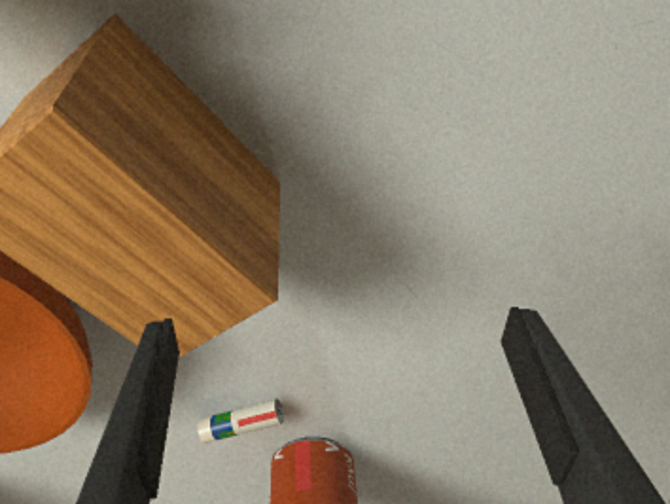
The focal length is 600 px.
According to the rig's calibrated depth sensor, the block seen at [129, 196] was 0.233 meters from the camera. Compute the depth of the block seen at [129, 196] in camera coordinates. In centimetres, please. 23.3 cm
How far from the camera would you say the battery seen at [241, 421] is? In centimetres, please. 48 cm
